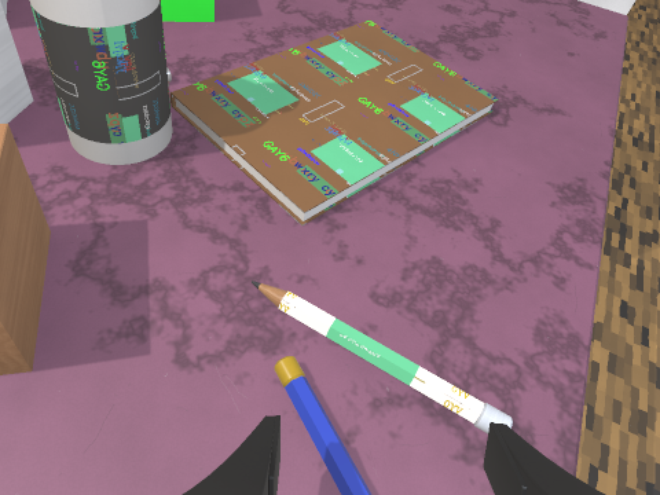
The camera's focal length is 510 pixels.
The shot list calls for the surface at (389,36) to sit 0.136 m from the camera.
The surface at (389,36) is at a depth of 0.391 m.
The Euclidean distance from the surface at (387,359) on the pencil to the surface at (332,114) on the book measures 0.165 m.
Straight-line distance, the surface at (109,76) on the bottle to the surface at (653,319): 1.357 m.
